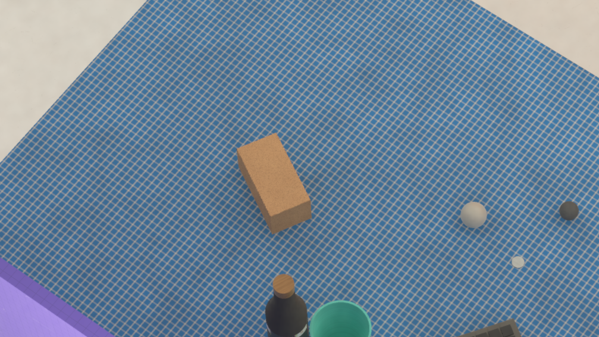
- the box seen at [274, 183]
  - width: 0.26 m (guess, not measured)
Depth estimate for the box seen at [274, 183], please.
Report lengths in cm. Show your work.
True size: about 7.4 cm
Opposite edges: (252, 194), (295, 172)
Apparent size = sqrt((295 - 252)^2 + (194 - 172)^2) = 48 px
Focal length: about 2230 px
Depth = focal length * true size / apparent size = 2230 * 7.4 / 48 = 343.8 cm
